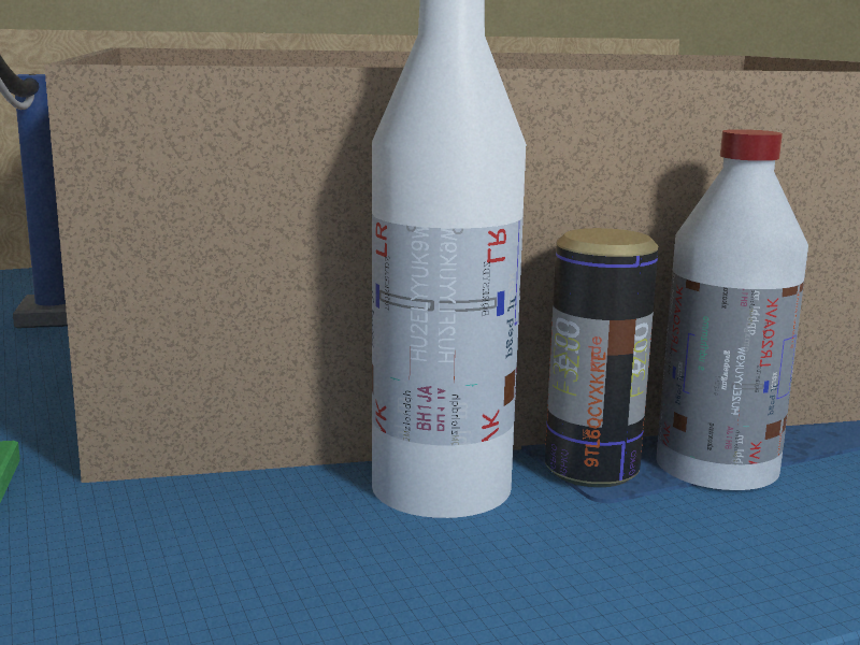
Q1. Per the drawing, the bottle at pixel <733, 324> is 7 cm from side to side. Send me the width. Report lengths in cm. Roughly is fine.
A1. 7

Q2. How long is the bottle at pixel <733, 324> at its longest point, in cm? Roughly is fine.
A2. 20

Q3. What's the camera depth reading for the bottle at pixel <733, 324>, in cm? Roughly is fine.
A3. 55

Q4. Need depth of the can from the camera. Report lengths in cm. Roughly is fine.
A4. 55

